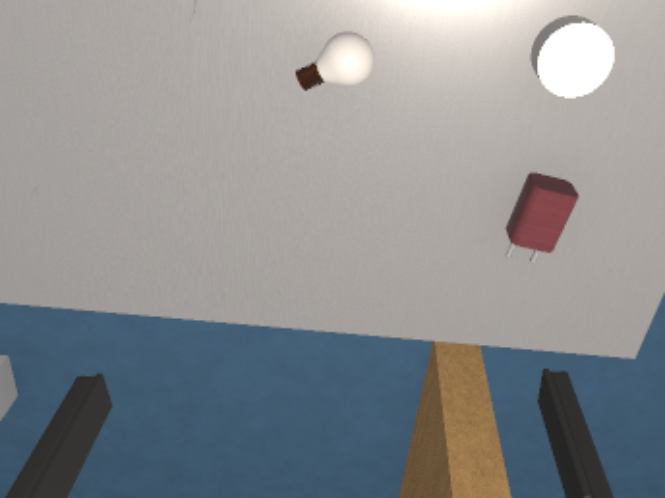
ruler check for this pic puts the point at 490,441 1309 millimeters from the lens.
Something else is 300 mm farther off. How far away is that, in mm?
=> 1609
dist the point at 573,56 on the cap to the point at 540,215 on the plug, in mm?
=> 106
